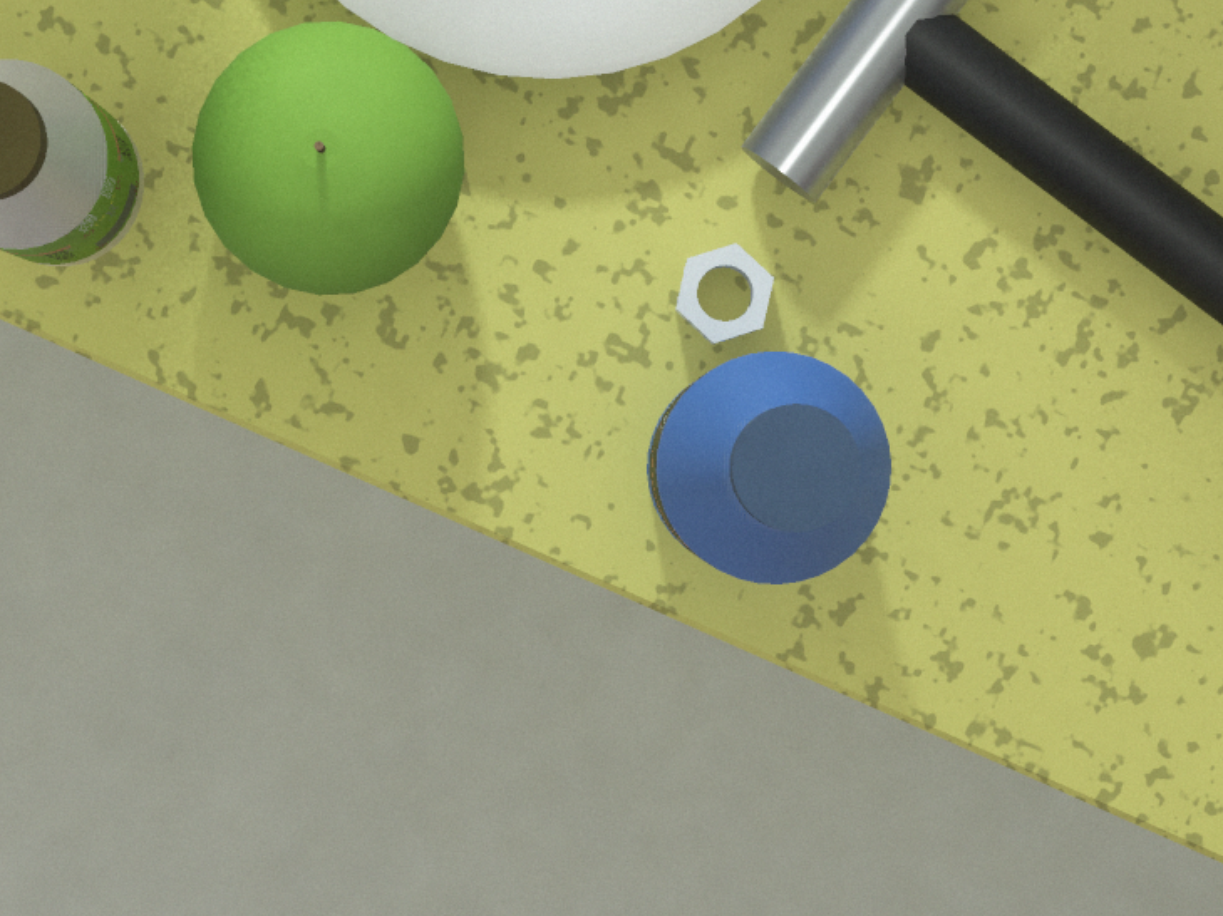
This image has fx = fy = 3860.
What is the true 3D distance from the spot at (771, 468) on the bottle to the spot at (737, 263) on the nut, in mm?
225 millimeters

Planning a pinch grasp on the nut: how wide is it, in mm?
29 millimeters

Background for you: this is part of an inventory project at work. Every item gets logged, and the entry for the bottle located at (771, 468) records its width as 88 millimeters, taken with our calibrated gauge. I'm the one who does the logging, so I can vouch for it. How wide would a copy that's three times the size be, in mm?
264 millimeters

